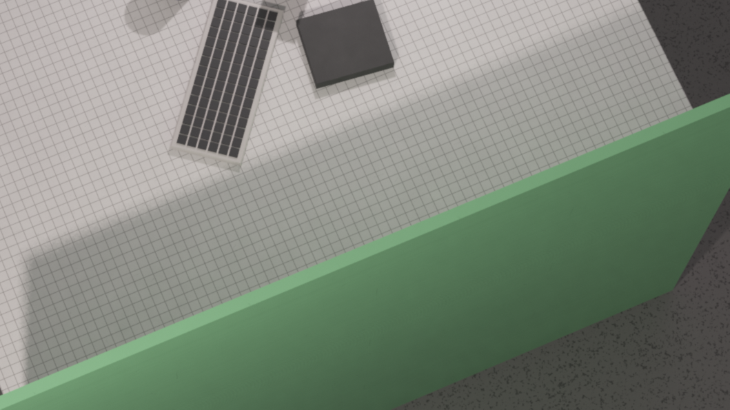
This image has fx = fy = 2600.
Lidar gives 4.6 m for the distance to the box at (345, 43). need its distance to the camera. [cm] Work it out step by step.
Distance = 460.0 cm (your figure)
So the depth is 460.0 cm.
